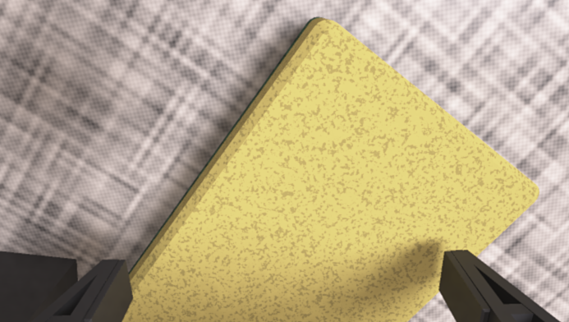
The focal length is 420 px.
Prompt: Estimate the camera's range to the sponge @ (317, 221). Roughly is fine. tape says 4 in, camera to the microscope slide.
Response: 4 in

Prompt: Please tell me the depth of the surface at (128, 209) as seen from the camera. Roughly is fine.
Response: 5 in

